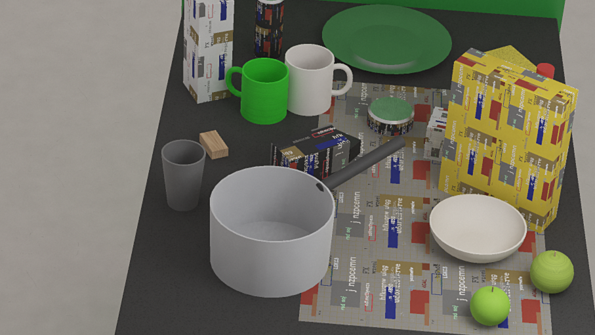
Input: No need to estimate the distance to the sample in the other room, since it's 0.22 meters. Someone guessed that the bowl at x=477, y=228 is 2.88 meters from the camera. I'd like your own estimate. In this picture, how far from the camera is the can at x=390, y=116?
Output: About 3.1 meters.
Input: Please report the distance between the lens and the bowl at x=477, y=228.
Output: Roughly 2.9 meters from the viewpoint.
